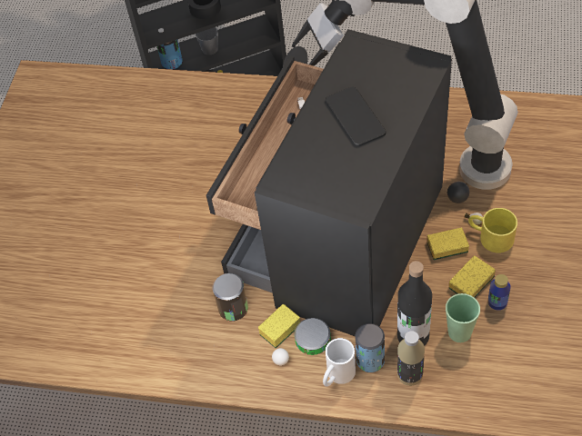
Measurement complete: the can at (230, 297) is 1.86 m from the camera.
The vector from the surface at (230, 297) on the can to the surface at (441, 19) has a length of 0.63 m.
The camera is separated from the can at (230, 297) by 1.86 m.
